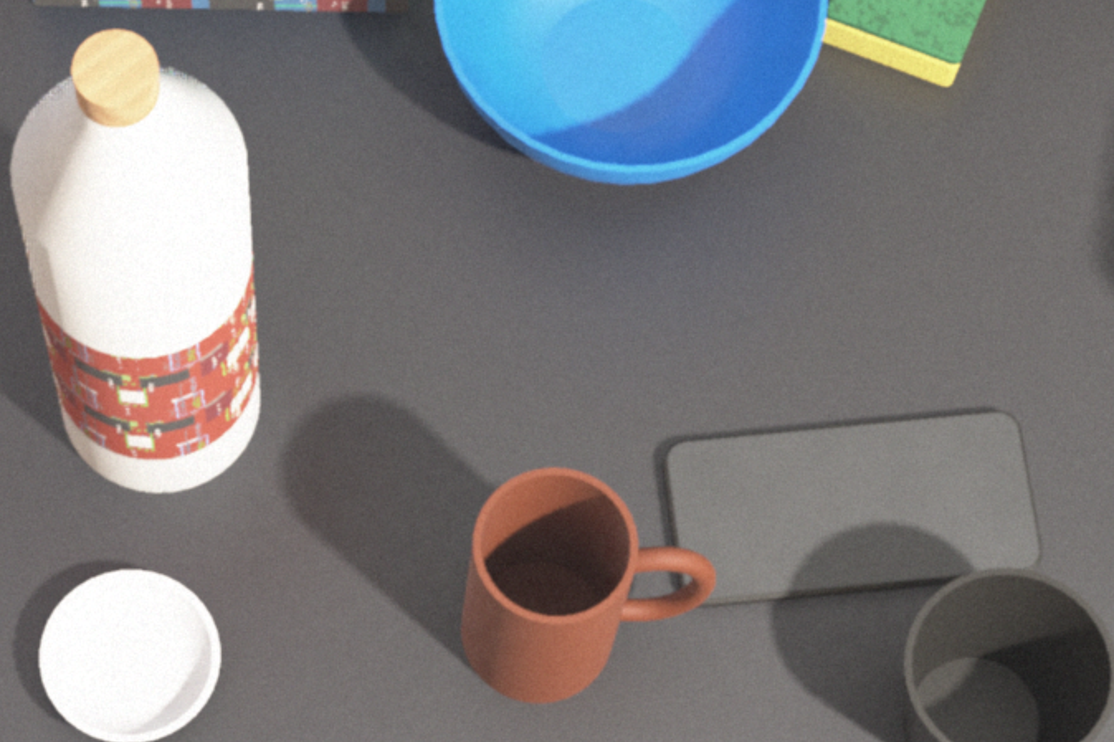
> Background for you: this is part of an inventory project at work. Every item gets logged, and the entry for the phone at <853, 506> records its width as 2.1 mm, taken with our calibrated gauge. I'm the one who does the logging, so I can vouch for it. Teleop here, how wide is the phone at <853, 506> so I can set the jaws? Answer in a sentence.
I think there's been a mix-up: it looks like 75 mm, not 2.1 mm.
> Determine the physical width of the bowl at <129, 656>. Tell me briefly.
76 mm
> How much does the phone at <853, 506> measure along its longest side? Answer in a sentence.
It's about 158 mm long.
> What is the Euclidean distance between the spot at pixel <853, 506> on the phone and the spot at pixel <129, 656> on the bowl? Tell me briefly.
Just about 320 mm.
